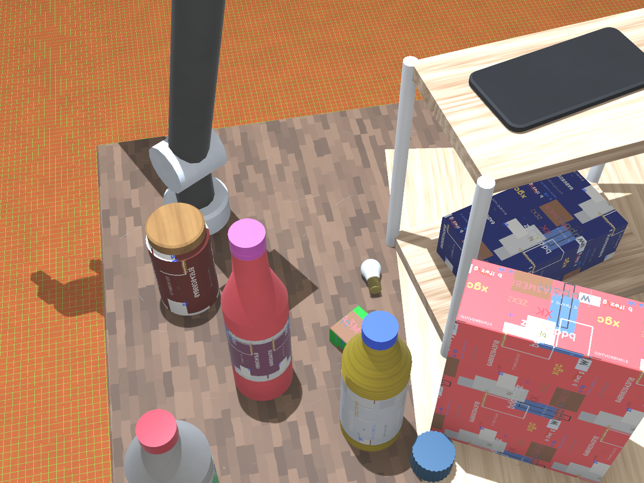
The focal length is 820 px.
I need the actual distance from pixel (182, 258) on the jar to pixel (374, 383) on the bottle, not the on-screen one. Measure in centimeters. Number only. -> 23.6
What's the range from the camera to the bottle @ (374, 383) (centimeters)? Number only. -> 68.9
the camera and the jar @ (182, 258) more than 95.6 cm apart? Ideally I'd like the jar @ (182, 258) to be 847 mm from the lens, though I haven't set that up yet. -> No.
